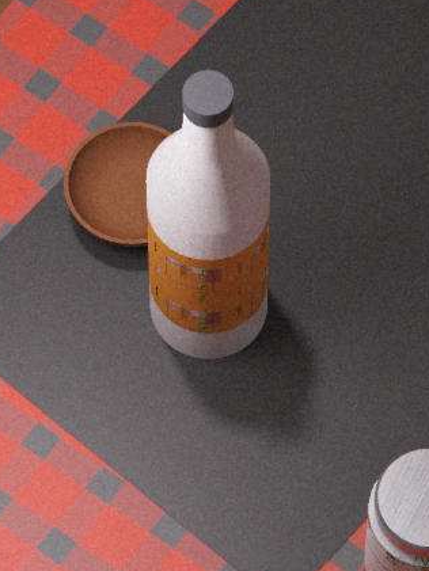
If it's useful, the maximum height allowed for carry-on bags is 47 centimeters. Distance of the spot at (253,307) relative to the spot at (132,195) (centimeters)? The distance is about 14 centimeters.
